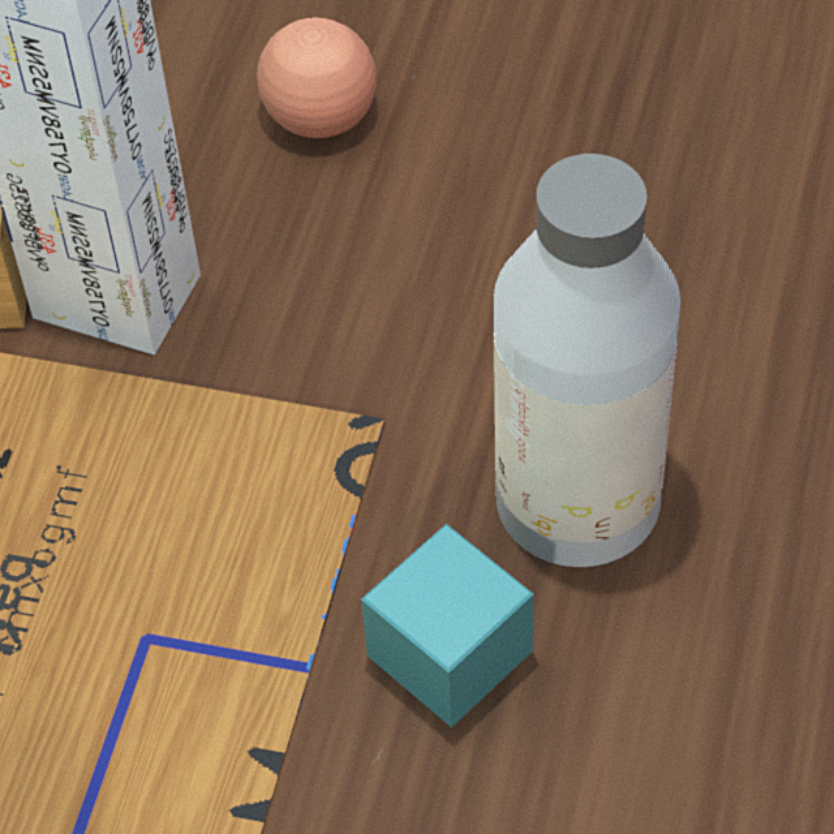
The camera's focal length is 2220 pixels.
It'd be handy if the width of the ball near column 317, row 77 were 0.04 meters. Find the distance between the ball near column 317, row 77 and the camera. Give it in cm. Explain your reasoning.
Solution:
True size ~ 4.2 cm
Opposite edges: (257, 78), (375, 78)
Size in pixels = 375 - 257 = 118 px
Distance = focal length * true size / size in pixels = 2220 * 4.2 / 118 = 79.0 cm
